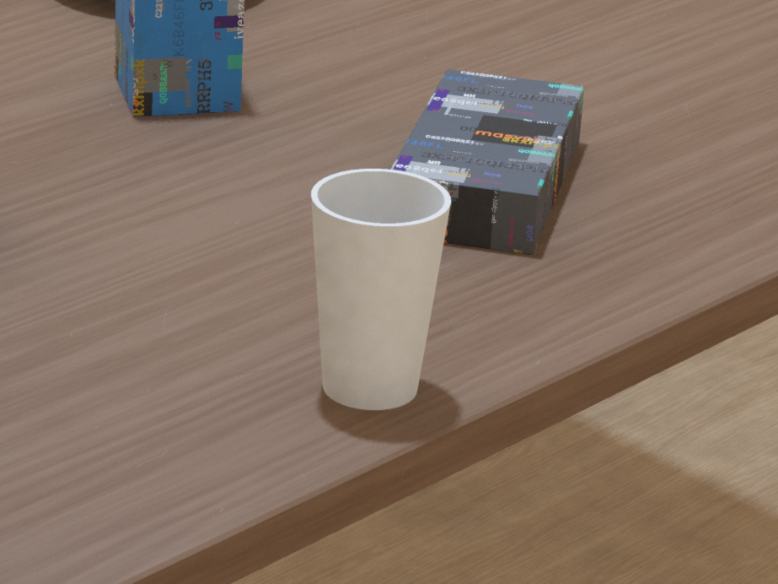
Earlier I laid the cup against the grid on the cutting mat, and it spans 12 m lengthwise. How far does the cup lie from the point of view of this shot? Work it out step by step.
12 m can't be right, so I'll go by the picture.
Actual span ≈ 12.2 cm
Edges: (380, 169), (380, 409)
Span in pixels = 409 - 169 = 240 px
Focal length ≈ 2620 px
Distance from the camera = focal length * actual span / span in pixels = 2620 * 12.2 / 240 = 133.2 cm
